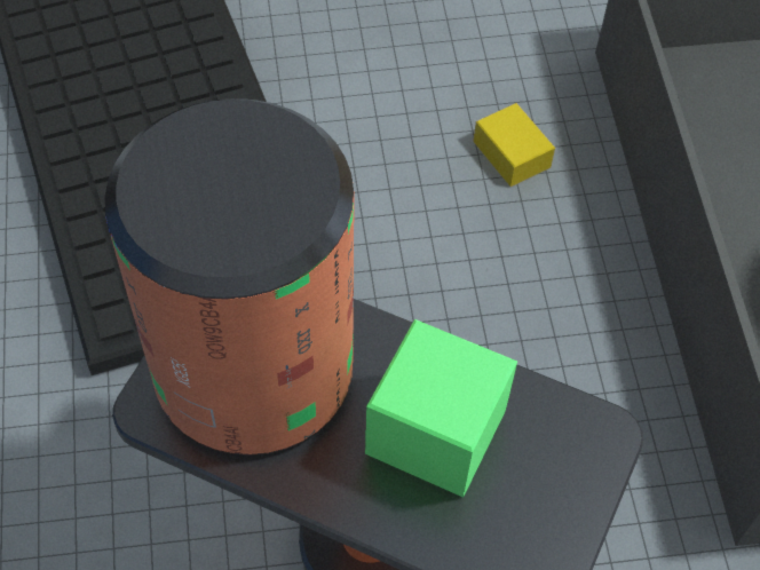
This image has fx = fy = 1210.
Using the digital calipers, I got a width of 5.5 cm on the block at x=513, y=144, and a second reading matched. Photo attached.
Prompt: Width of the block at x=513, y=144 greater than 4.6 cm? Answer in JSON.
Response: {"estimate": true}

